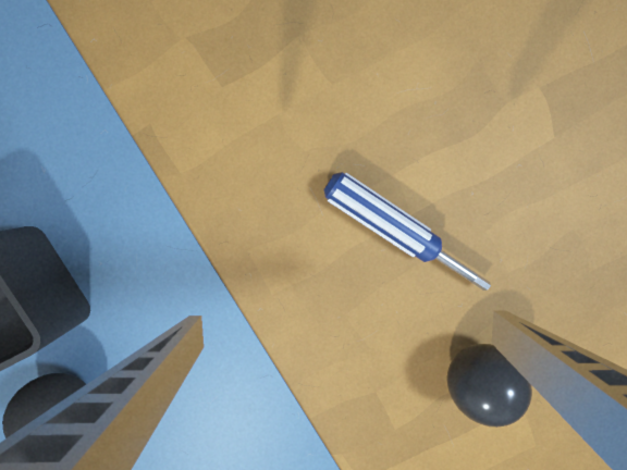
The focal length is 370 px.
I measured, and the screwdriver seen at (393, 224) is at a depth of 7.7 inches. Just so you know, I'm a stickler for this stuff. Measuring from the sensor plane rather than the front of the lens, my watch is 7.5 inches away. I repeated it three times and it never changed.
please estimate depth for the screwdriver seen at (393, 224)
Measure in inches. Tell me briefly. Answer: 7.7 inches.
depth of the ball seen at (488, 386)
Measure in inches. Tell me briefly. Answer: 7.4 inches from the camera.
